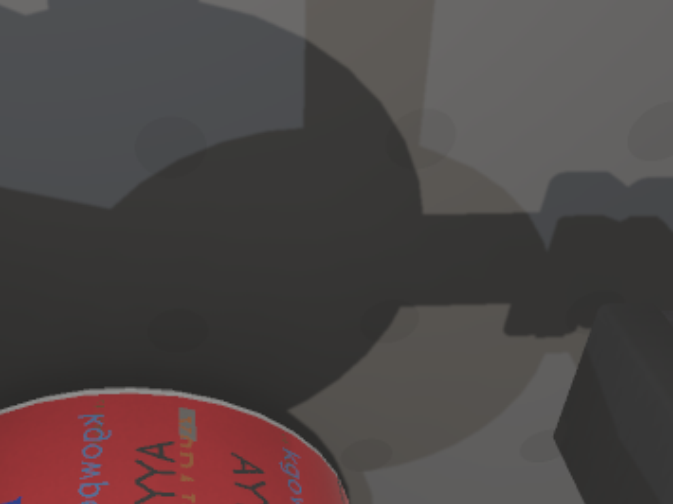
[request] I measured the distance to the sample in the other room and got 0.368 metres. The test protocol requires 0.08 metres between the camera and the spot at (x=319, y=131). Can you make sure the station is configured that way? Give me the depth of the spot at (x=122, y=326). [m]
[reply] It's roughly 0.122 metres from the lens.
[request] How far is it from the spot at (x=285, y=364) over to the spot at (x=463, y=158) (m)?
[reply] Close to 0.045 metres.
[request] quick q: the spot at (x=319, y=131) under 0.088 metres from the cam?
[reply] No
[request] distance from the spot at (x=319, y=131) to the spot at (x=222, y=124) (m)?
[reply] The distance is about 0.013 metres.
